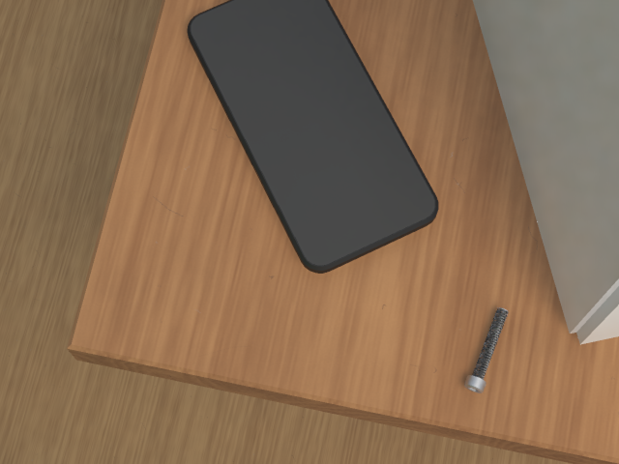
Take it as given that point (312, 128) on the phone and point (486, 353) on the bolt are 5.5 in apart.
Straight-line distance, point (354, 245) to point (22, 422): 30.5 in.
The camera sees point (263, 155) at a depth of 23.6 in.
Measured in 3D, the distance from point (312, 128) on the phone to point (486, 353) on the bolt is 5.5 in.
